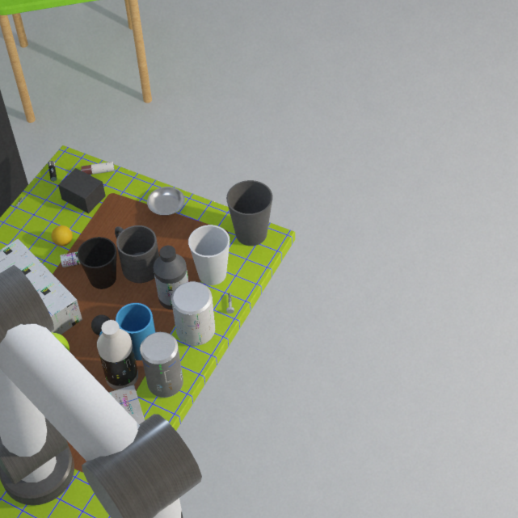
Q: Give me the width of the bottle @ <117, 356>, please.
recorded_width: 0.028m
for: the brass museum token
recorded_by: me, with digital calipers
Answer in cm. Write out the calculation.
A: Distance from the camera ≈ 178.4 cm
Opposite edges: (100, 358), (133, 350)
Apparent span = √((133 − 100)² + (358 − 350)²) = 34 px
Focal length ≈ 1010 px
True span = distance from the camera × apparent span ÷ focal length = 178.4 × 34 ÷ 1010 = 6.0 cm
